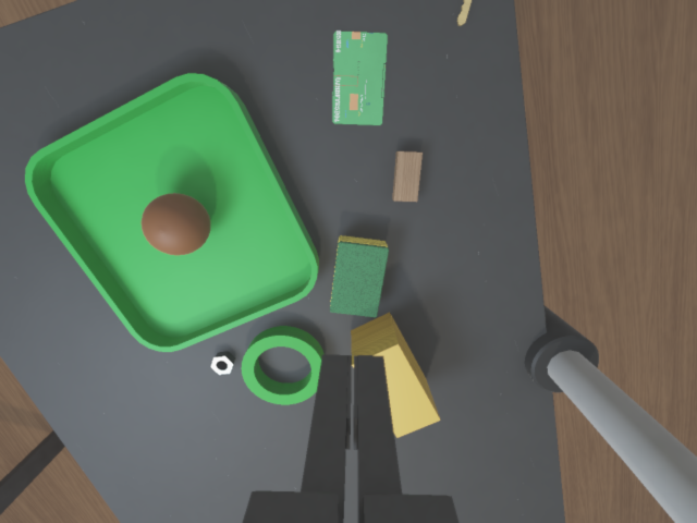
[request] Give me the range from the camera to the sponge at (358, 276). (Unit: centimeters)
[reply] About 38.3 centimeters.
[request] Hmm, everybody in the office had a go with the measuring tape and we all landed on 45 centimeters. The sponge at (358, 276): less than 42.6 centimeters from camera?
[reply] Nope.
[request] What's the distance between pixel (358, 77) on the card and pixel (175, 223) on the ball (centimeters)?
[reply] About 28.1 centimeters.
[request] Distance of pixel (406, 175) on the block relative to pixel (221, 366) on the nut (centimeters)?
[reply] About 40.8 centimeters.
